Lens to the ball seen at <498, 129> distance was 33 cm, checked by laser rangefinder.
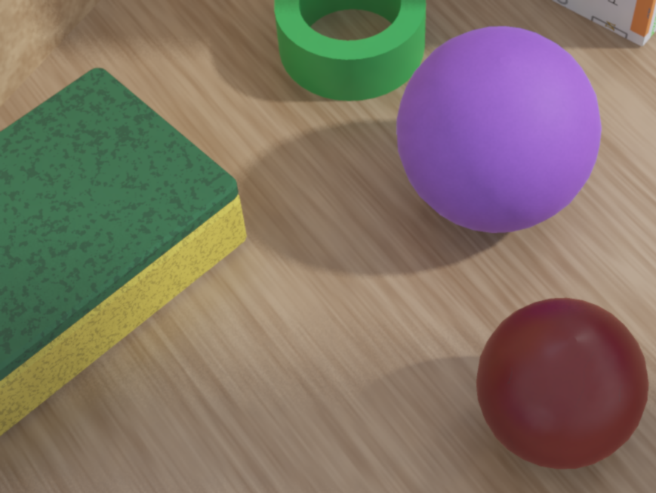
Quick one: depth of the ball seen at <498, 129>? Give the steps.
Depth = 33.0 cm (as stated)
There's nothing to calculate: the depth is 33.0 cm.
